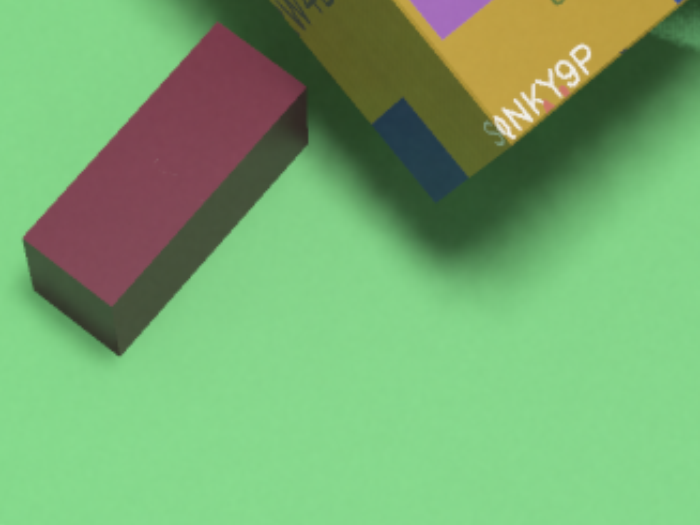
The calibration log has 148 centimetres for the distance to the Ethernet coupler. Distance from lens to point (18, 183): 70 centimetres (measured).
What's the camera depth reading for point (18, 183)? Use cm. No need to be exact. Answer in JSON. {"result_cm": 70}
